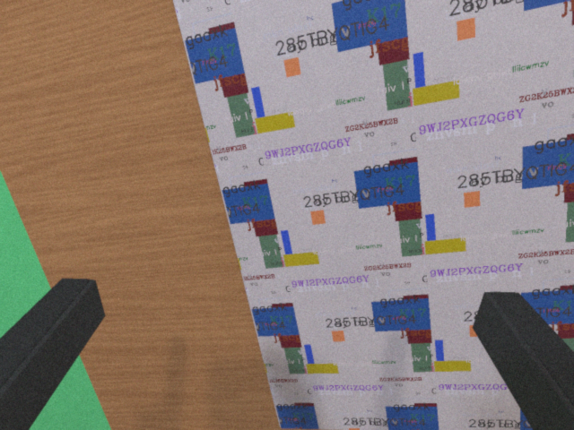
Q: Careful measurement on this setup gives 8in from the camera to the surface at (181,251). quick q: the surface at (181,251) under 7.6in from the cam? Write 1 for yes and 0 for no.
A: 0
